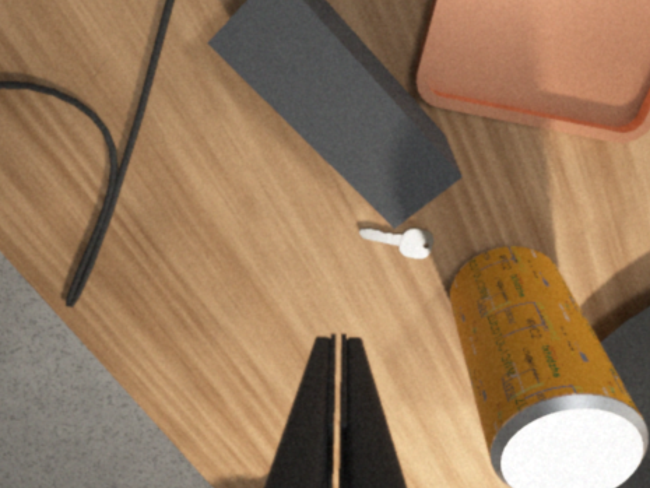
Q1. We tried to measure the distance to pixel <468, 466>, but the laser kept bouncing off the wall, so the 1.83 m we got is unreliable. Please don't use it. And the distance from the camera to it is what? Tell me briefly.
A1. That's 0.44 m.

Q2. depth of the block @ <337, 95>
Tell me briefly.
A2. The camera is 0.24 m from the block @ <337, 95>.

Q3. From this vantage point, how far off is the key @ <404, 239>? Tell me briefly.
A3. 0.33 m from the camera.

